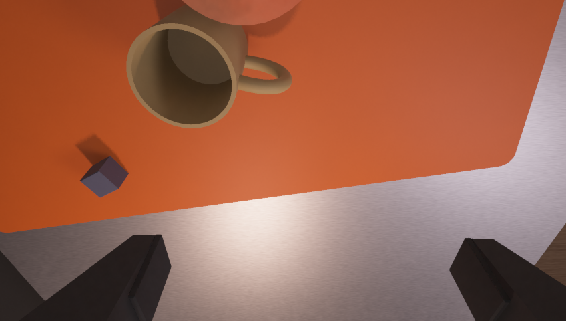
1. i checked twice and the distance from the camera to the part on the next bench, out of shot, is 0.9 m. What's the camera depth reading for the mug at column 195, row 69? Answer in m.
0.258 m
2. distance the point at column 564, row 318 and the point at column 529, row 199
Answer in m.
0.355 m
